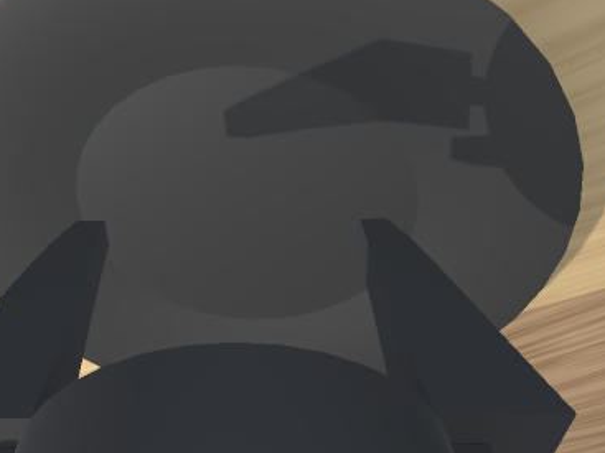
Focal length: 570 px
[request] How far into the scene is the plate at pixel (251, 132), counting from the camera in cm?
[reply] Roughly 20.5 centimeters
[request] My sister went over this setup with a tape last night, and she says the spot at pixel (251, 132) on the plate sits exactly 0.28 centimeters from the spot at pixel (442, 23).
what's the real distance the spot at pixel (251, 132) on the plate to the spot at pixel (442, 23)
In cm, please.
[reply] 0.28 centimeters can't be right. It looks like about 7.4 centimeters.
